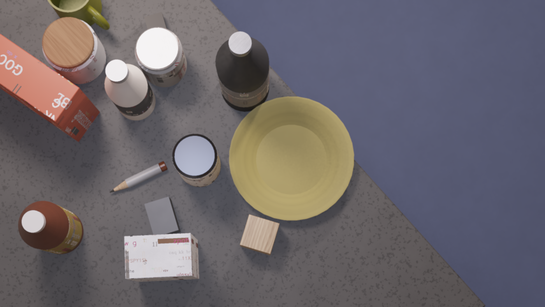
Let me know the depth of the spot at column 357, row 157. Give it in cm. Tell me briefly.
Maybe 251 centimetres.
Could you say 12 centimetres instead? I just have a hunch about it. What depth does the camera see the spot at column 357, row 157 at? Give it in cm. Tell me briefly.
Maybe 251 centimetres.
